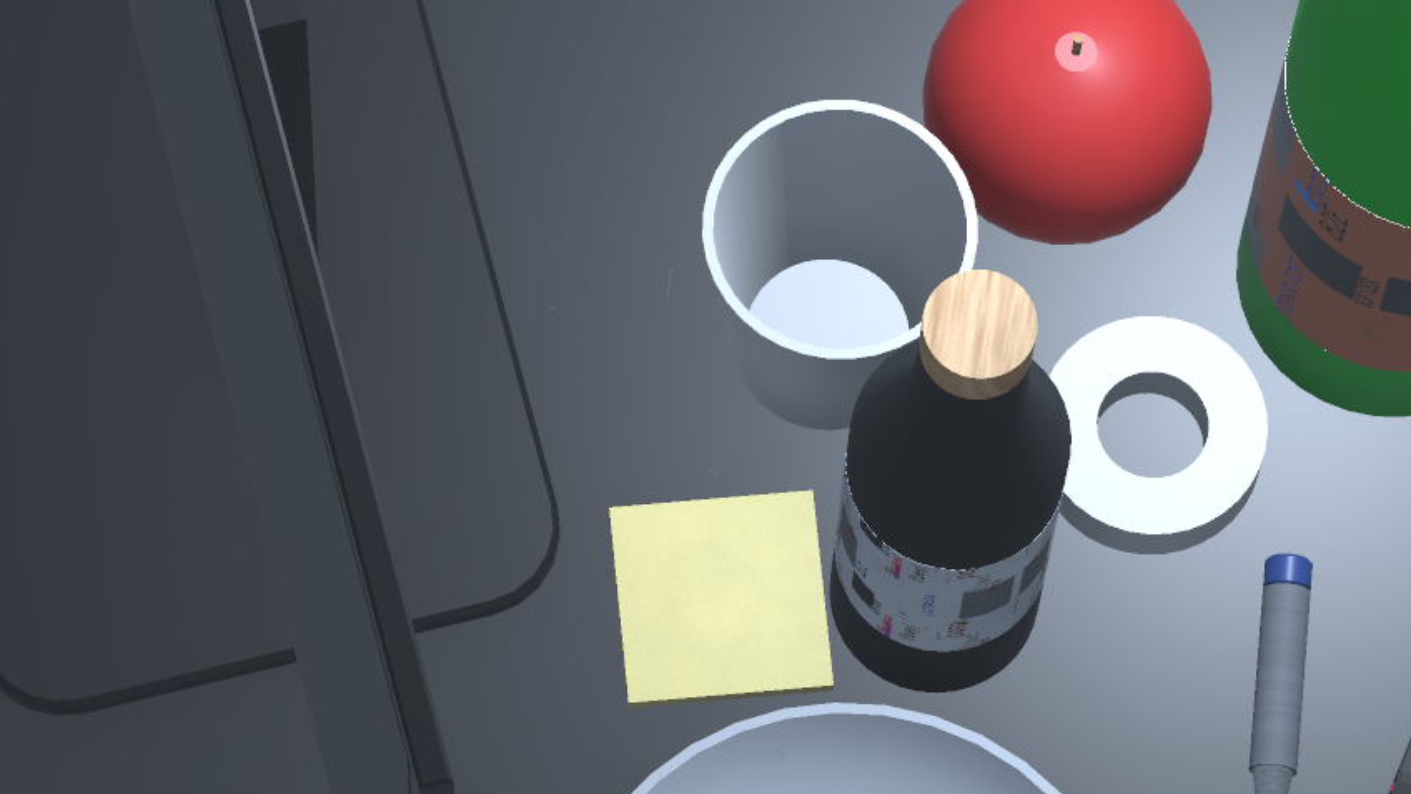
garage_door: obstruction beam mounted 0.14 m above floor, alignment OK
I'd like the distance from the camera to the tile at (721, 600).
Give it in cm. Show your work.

Actual span ≈ 5.8 cm
Edges: (618, 608), (822, 590)
Apparent span = √((822 - 618)² + (608 - 590)²) = 205 px
Focal length ≈ 8640 px
Depth = focal length × actual span / apparent span = 8640 × 5.8 / 205 = 244.4 cm
